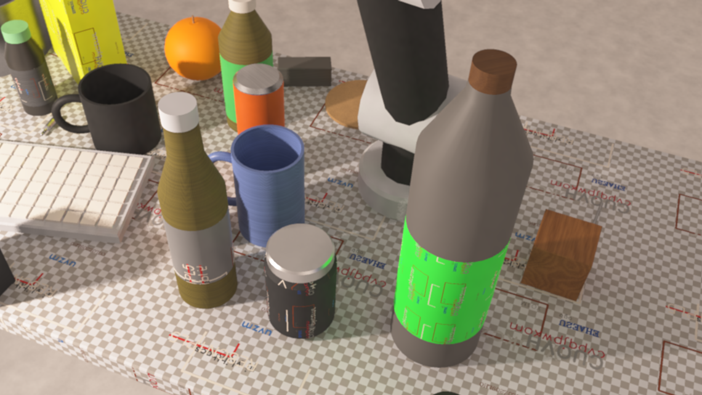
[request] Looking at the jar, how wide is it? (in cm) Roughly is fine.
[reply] 6 cm.
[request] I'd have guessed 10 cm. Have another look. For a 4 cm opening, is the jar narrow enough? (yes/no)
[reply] No.
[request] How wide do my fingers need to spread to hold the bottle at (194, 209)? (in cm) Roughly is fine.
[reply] 6 cm.
